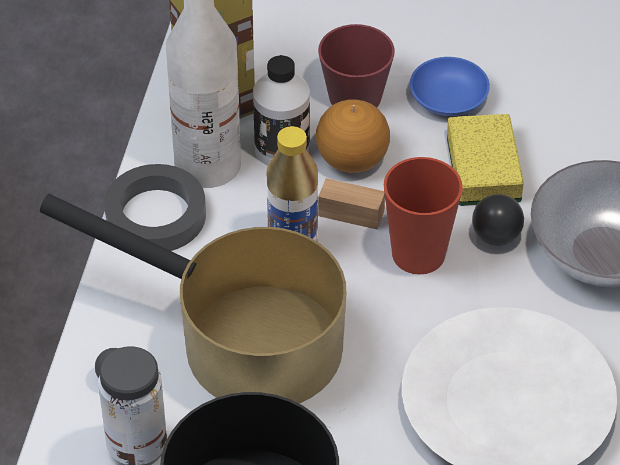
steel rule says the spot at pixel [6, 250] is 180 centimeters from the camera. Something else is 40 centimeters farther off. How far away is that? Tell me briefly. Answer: That would be 220 centimeters.
